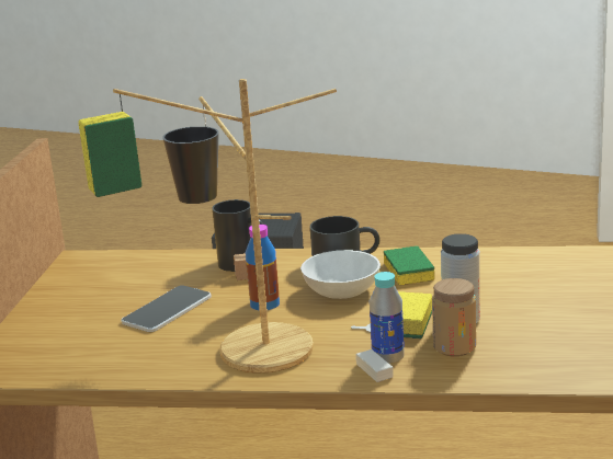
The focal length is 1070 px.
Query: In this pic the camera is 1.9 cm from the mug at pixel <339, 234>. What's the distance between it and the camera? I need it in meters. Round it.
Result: That 1.9 cm doesn't fit this picture. I'd estimate 1.9 meters.
